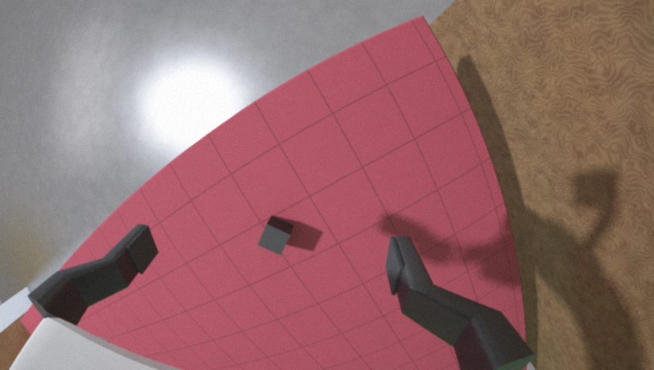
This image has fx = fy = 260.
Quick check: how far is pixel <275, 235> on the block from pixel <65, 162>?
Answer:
approx. 1.399 m
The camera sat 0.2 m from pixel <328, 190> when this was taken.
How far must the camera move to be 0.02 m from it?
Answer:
0.18 m
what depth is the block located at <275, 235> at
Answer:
approx. 0.188 m
